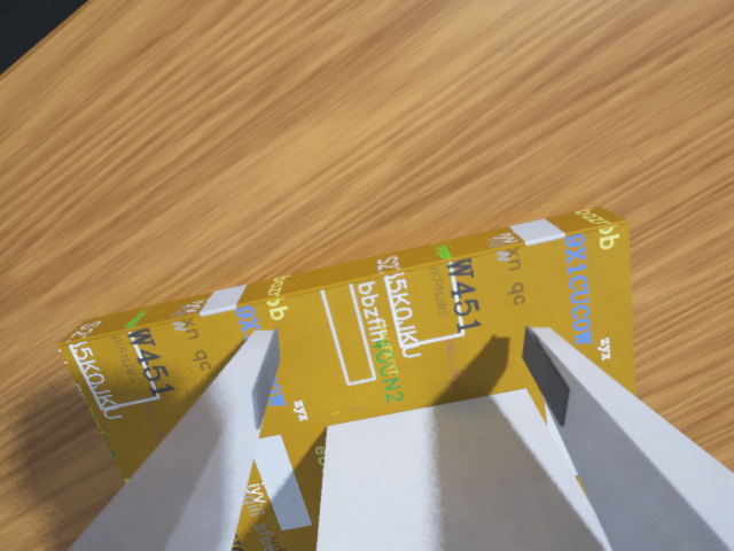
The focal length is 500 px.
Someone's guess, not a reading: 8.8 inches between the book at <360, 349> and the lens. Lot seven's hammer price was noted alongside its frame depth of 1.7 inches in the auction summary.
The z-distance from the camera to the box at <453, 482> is 5.3 inches.
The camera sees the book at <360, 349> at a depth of 6.3 inches.
